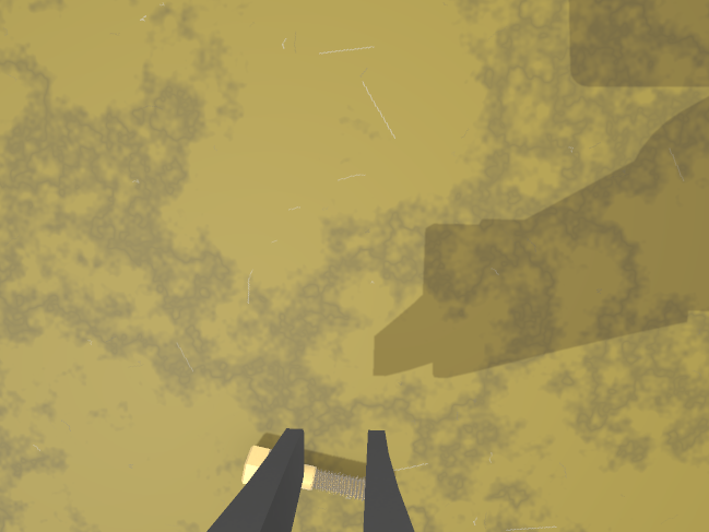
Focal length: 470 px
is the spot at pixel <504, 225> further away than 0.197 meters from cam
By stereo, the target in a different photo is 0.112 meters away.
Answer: no
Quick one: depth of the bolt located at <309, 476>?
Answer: The depth is 0.159 meters.
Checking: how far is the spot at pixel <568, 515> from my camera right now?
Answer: About 0.164 meters from the camera.
